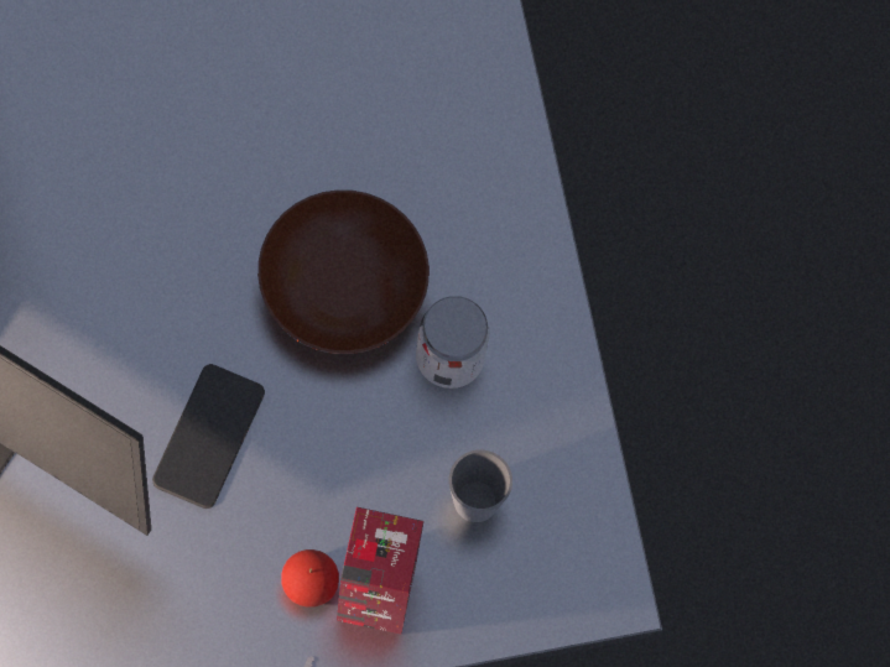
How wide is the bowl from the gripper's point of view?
Just about 0.18 metres.
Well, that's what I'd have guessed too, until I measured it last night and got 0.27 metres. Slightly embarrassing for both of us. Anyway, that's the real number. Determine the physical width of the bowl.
0.27 metres wide.
